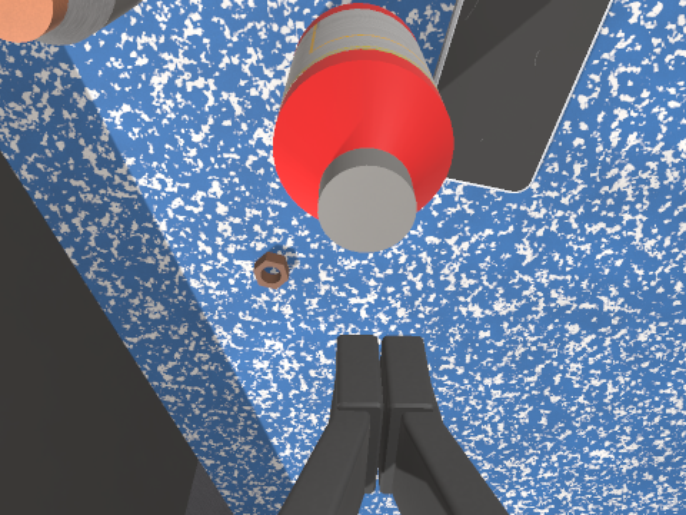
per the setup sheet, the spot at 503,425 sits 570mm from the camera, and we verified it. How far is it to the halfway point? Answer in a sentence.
Going by the figure you gave, it's 285mm.
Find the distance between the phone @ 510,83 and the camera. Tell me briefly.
Depth: 377mm.
